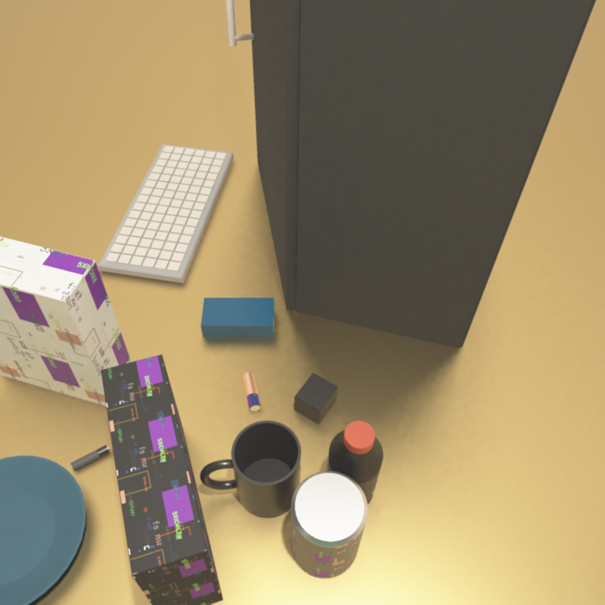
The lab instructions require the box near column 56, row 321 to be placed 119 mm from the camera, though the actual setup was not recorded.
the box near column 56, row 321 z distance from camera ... 640 mm
